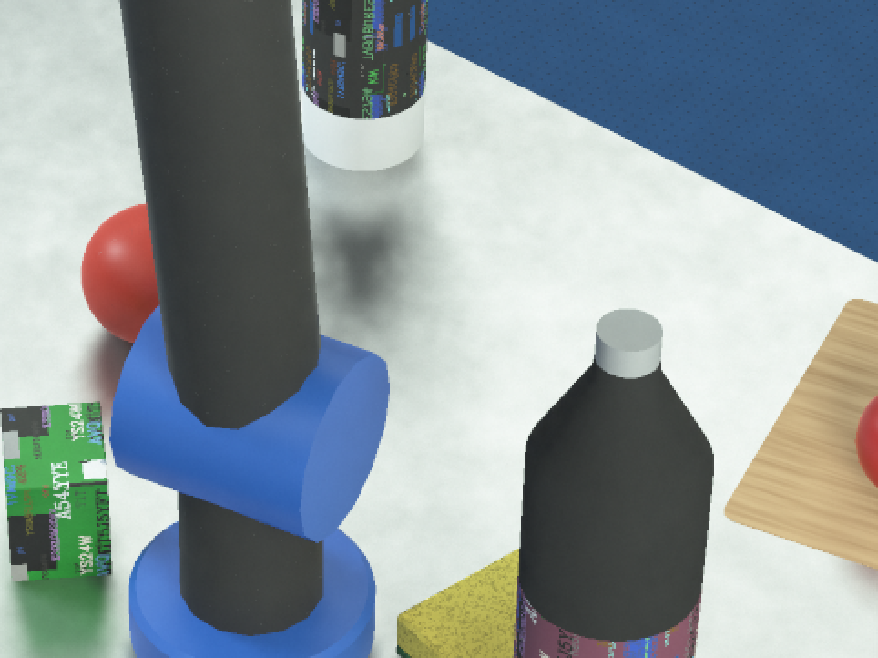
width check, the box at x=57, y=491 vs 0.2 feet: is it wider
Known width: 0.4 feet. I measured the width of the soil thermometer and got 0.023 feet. Yes.
